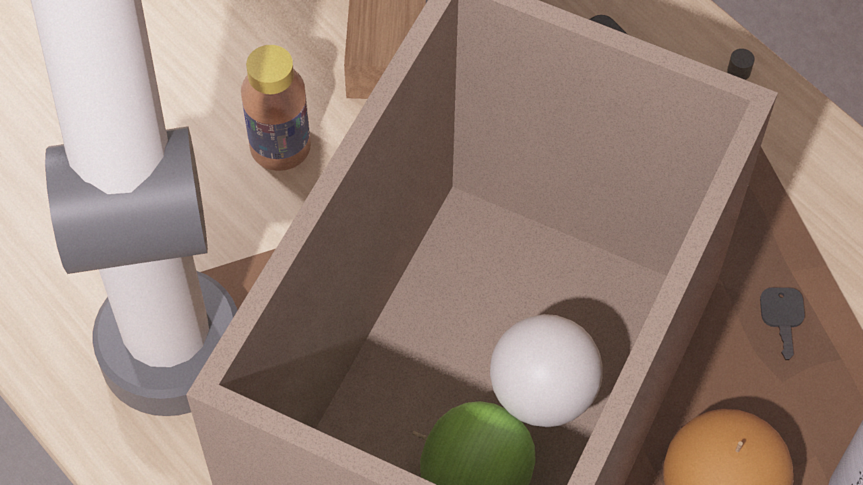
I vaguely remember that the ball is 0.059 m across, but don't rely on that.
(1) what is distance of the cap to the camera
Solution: 1.191 m from the camera.
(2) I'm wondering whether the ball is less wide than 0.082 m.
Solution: Yep.
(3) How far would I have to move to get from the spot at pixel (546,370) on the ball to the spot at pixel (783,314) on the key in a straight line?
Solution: Around 0.21 m.
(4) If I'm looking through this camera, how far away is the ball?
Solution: Its depth is about 0.976 m.
